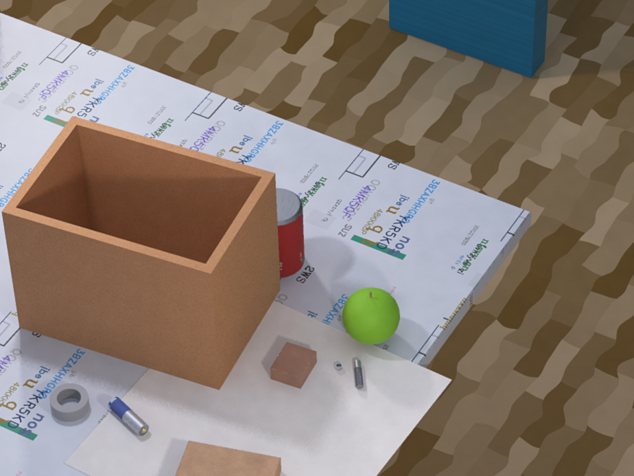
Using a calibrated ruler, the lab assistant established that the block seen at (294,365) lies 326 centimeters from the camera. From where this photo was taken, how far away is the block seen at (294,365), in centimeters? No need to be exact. 326
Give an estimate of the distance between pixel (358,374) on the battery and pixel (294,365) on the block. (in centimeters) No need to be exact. 9
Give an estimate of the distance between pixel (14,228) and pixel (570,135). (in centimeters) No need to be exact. 169
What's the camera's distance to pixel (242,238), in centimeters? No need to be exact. 318
